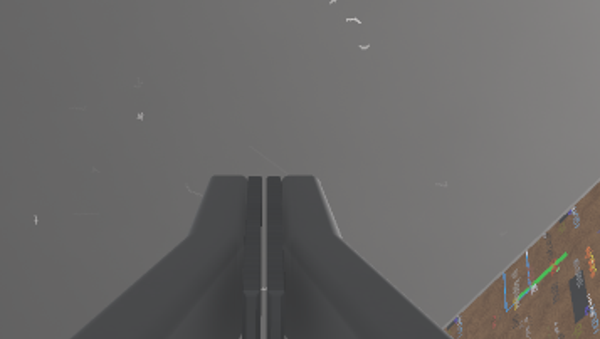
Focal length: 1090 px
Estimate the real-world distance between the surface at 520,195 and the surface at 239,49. 4.9 inches.
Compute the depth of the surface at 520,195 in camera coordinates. 17.2 inches.
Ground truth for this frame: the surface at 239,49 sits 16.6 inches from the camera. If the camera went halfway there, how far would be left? 8.3 inches.
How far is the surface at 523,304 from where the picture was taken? 51.4 inches.
